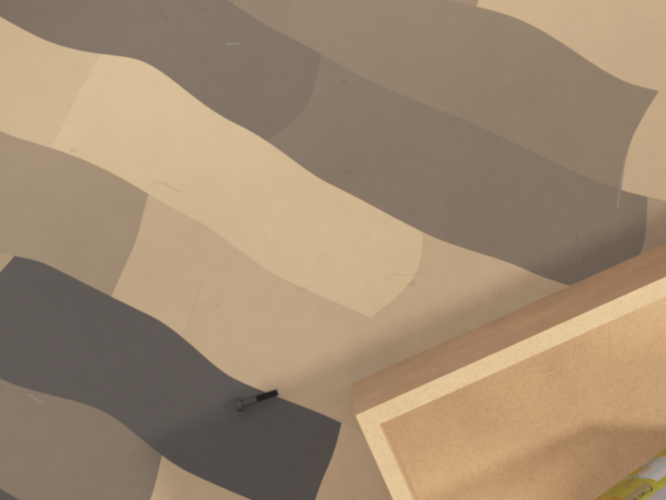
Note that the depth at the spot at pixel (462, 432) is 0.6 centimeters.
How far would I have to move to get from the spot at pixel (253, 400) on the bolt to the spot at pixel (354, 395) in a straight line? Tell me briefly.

It's about 7 centimeters.

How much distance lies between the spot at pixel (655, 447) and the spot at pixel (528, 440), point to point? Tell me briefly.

Just about 6.4 centimeters.

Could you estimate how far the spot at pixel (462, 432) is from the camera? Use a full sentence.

I think there's been a mix-up: it looks like 63.6 centimeters, not 0.6 centimeters.

